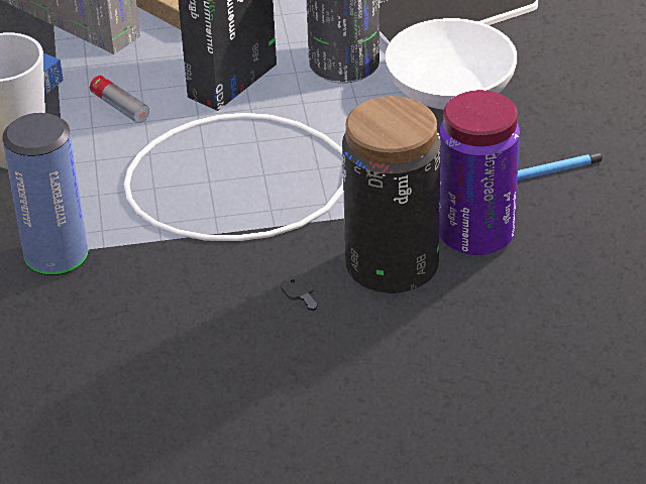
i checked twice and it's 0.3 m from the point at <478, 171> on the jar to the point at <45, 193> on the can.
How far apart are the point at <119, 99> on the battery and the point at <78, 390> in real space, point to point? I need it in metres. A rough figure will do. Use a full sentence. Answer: The segment joining the point at <119, 99> on the battery and the point at <78, 390> has a length of 0.3 m.
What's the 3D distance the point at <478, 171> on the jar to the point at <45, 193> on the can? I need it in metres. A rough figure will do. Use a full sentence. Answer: From the point at <478, 171> on the jar to the point at <45, 193> on the can it is 0.3 m.
